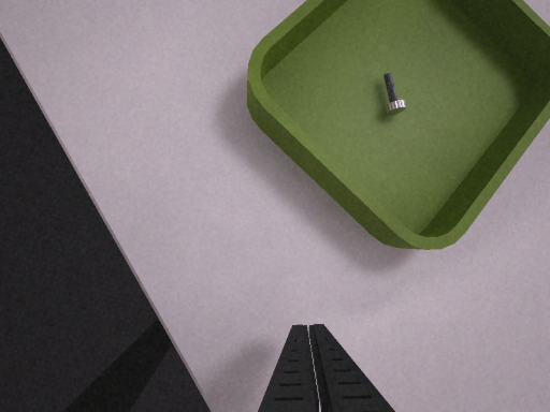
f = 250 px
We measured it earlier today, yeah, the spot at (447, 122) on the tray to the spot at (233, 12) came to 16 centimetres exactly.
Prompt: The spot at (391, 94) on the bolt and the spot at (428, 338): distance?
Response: Roughly 15 centimetres

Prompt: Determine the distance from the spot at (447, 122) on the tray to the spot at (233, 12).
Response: 16 centimetres

